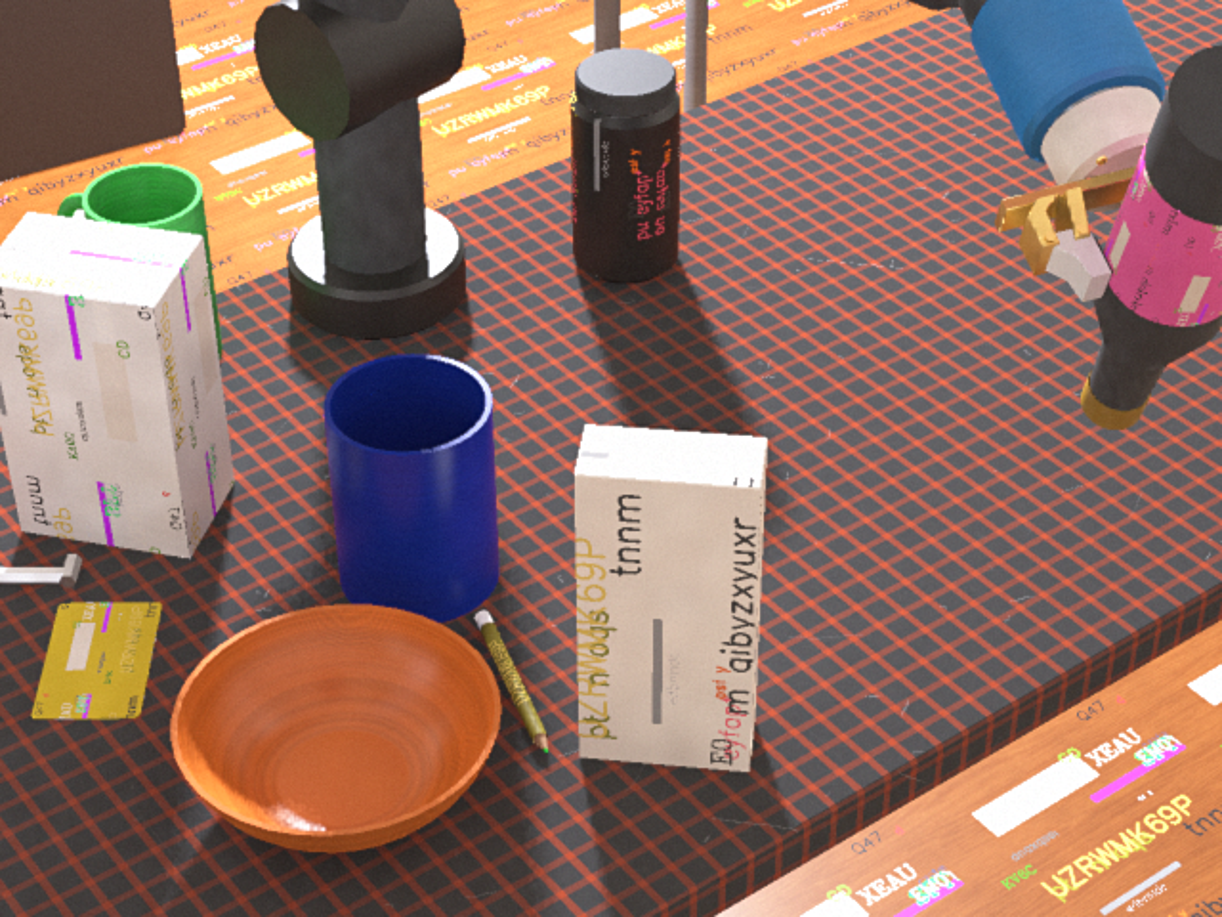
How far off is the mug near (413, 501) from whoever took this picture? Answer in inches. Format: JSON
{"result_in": 47.9}
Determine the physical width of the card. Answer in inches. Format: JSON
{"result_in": 2.2}
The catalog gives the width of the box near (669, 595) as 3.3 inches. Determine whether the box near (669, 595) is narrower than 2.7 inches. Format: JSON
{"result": false}
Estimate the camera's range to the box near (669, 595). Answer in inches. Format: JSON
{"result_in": 44.2}
